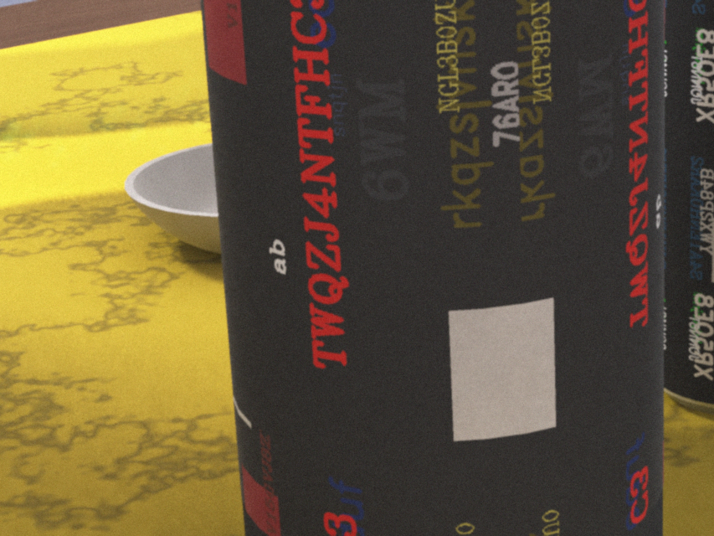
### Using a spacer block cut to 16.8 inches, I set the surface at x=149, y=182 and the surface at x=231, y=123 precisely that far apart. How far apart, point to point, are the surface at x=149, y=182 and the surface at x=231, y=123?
16.8 inches, going by the figure you gave.

